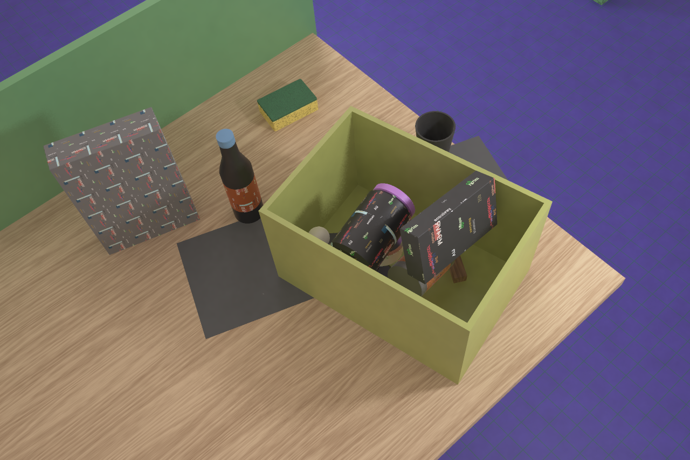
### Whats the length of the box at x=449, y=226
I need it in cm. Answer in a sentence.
I'd put the box at x=449, y=226 at 18.8 cm.

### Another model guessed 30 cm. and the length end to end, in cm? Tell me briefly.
Roughly 18.8 cm.

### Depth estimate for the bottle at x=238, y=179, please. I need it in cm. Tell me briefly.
Estimated at 122.8 cm.

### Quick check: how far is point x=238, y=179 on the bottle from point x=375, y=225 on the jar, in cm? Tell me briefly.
Estimated: 28.5 cm.

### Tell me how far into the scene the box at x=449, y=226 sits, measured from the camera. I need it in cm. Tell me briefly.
Looks like 105.1 cm.

